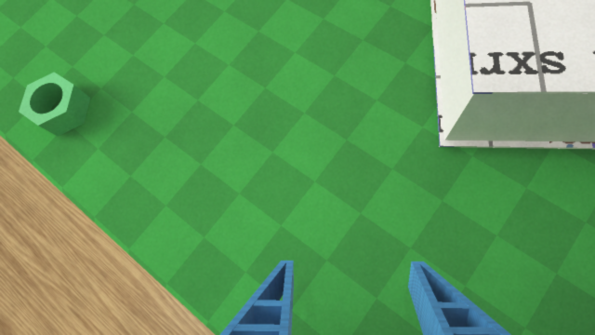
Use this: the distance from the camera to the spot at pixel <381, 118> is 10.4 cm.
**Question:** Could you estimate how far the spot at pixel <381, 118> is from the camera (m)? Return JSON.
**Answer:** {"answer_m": 0.104}

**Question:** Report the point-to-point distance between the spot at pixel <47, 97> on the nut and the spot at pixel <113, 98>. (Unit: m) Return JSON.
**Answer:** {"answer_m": 0.02}

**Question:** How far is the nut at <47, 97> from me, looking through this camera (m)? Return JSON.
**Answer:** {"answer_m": 0.116}

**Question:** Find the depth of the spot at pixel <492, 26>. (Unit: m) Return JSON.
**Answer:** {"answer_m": 0.076}

